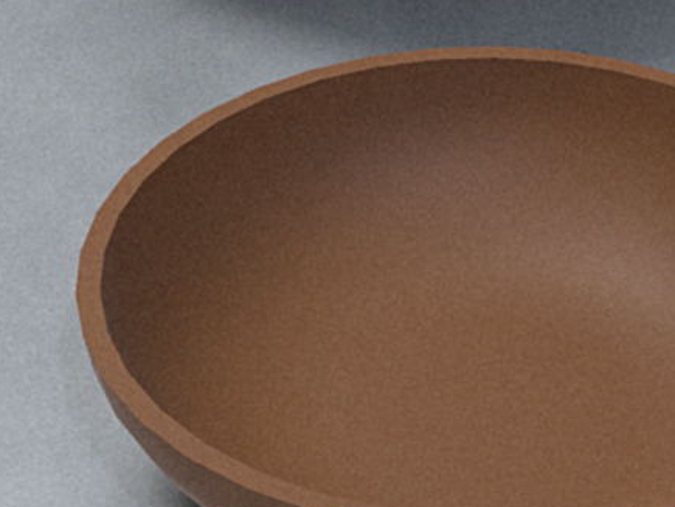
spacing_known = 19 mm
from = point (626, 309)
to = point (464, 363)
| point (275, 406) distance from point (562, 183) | 42 mm |
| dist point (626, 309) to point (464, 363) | 19 mm |
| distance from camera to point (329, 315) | 277 mm |
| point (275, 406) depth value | 265 mm |
